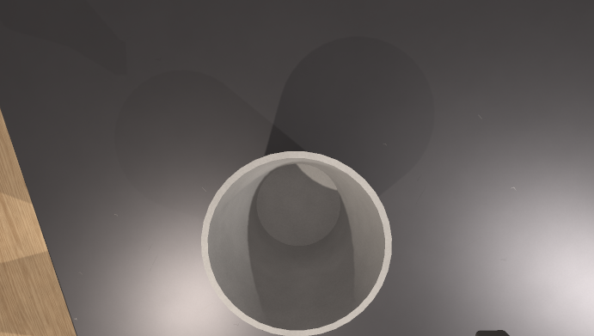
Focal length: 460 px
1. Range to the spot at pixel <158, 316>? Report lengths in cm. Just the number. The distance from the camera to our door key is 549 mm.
31.5
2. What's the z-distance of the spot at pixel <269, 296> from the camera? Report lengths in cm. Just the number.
23.7
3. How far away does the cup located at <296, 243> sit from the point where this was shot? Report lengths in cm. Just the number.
30.3
